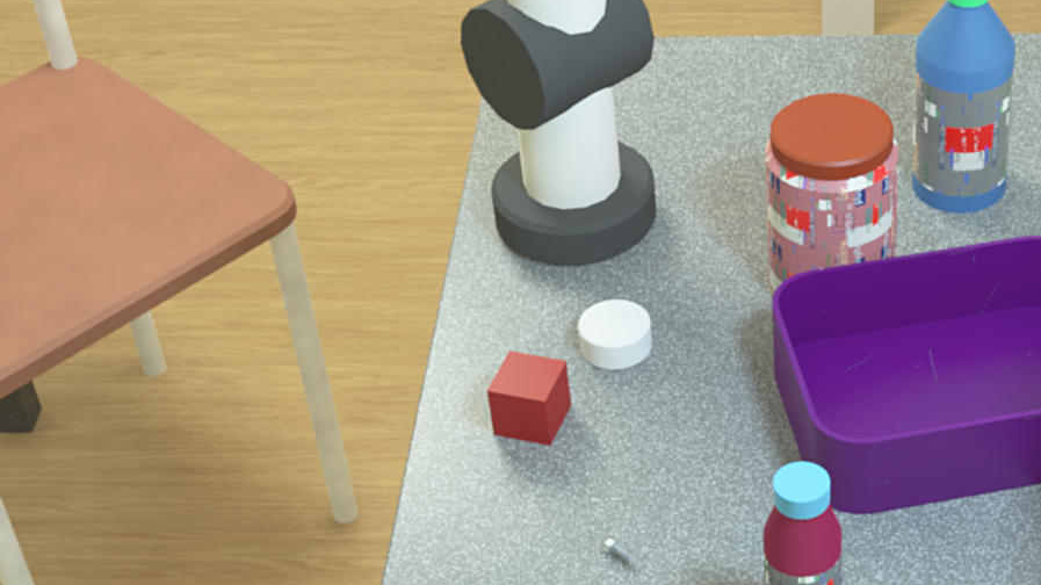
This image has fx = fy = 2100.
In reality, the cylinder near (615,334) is 0.05 m wide.
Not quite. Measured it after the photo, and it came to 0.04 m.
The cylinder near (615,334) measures 0.04 m across.
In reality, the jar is 0.07 m wide.
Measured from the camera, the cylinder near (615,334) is 1.19 m away.
